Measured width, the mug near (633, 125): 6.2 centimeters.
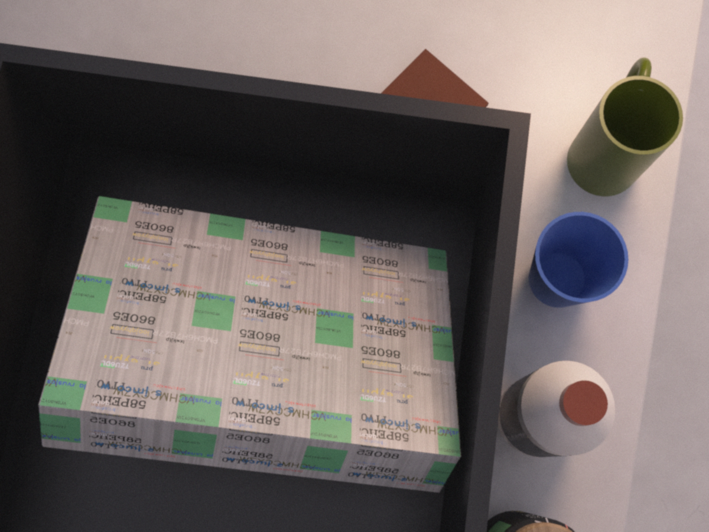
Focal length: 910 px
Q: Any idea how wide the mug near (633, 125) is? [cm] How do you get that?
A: True span ≈ 6.2 cm, as given
Answer: 6.2 cm
